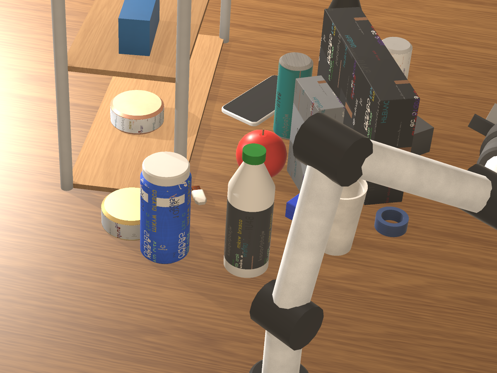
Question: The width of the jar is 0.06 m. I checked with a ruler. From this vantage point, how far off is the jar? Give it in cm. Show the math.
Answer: Physical size ≈ 6.0 cm (given)
Opposite edges: (140, 207), (190, 207)
Size in pixels = 190 − 140 = 50 px
Focal length ≈ 1090 px
Distance = focal length × physical size ÷ size in pixels = 1090 × 6.0 ÷ 50 = 130.8 cm
